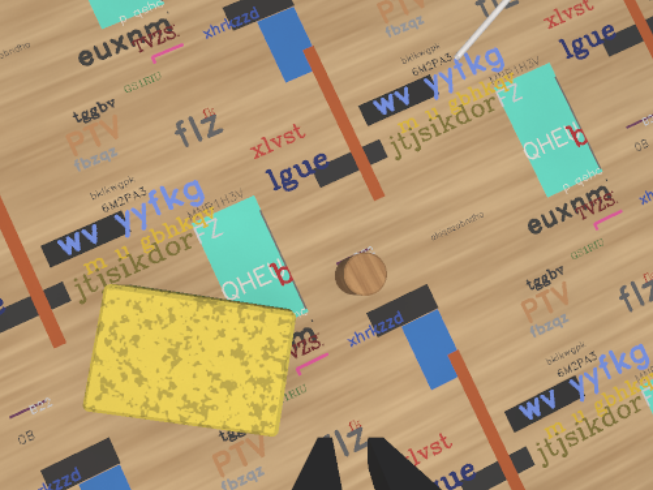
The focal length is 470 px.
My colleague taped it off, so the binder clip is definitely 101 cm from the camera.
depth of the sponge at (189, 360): 21 cm.
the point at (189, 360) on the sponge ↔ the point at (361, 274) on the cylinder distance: 9 cm.
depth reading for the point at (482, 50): 28 cm.
